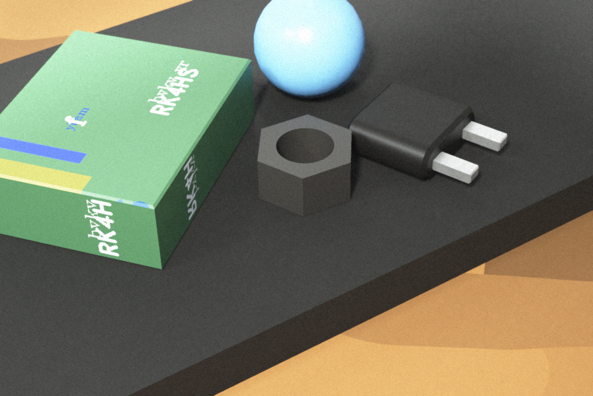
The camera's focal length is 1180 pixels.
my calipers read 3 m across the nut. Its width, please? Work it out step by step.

3 m can't be right, so I'll go by the picture.
Distance ≈ 40.5 cm
Endpoints: (257, 164), (350, 166)
Size in the image = √((350 - 257)² + (166 - 164)²) = 93 px
Actual size = distance × size in the image / focal length = 40.5 × 93 / 1180 = 3.2 cm
